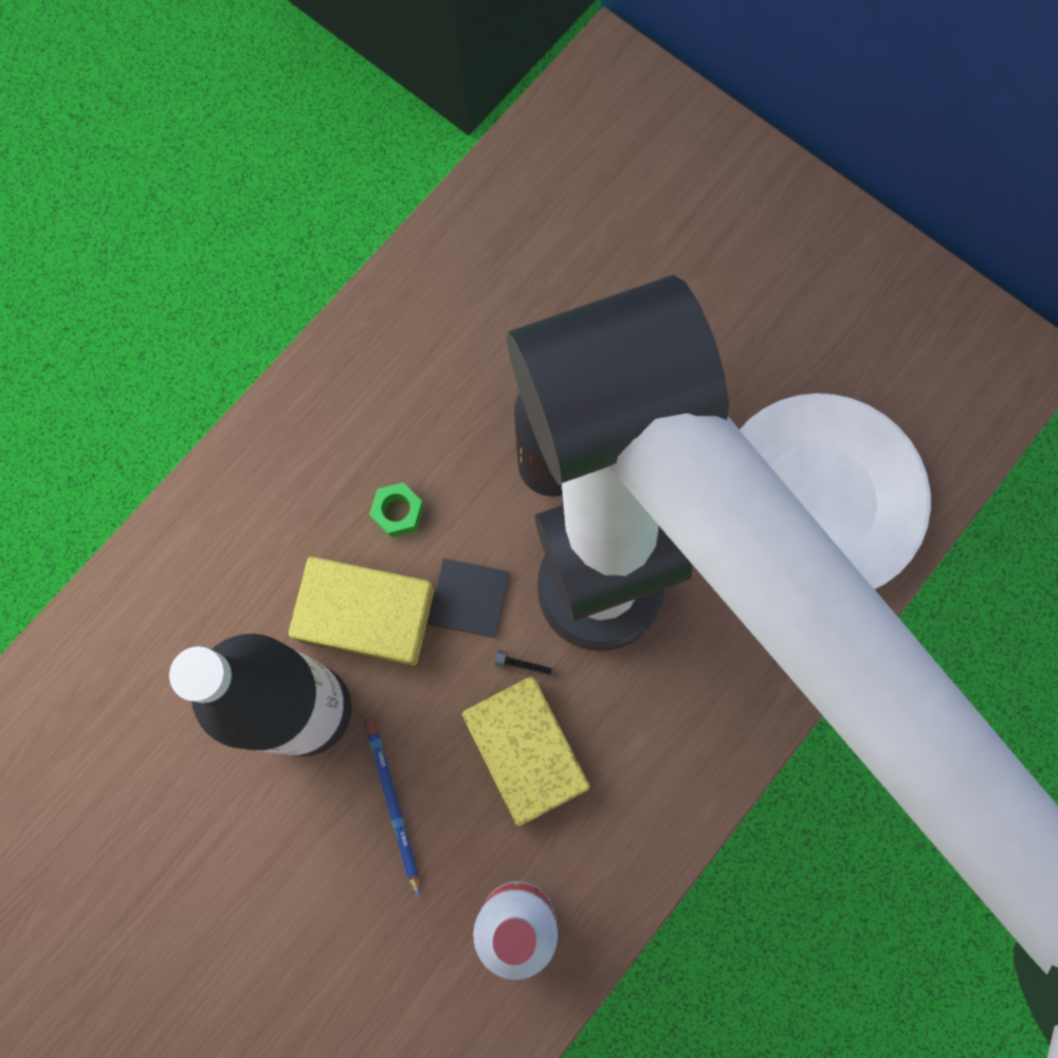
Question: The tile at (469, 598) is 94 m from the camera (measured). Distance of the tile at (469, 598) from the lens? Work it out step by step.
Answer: 94 m can't be right, so I'll go by the picture.
Physical size ≈ 5.6 cm
Endpoints: (436, 591), (501, 604)
Size in pixels = √((501 − 436)² + (604 − 591)²) = 66 px
Focal length ≈ 1130 px
Distance from the camera = focal length × physical size / size in pixels = 1130 × 5.6 / 66 = 95.9 cm
